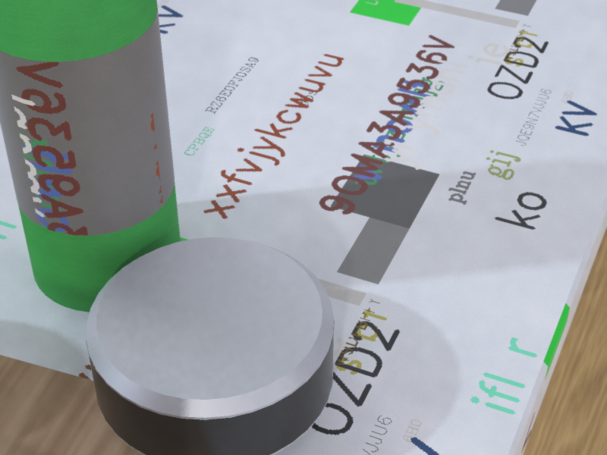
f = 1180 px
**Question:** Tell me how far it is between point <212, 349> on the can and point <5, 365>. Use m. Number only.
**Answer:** 0.09

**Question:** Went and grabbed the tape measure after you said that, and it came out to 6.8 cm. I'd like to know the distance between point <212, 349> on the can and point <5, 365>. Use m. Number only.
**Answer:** 0.068

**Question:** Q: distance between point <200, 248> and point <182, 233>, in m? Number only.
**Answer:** 0.048

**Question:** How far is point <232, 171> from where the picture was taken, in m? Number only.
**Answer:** 0.392

